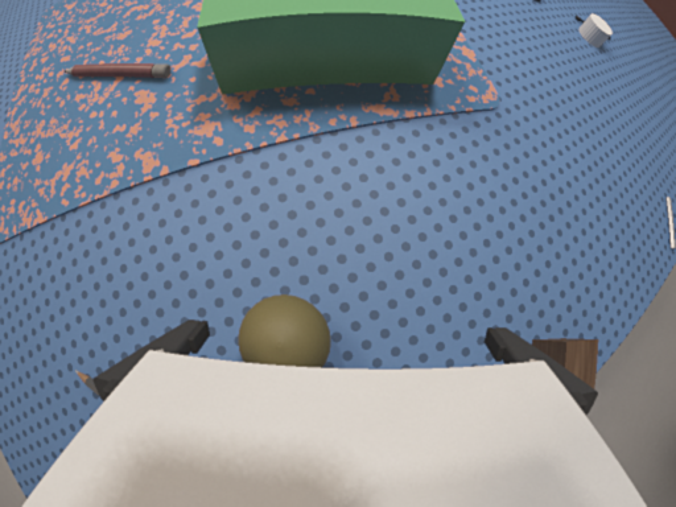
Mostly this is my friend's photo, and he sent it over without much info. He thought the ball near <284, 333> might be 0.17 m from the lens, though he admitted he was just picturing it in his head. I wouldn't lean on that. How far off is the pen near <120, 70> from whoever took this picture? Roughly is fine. 0.19 m.
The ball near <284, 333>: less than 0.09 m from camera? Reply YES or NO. NO.
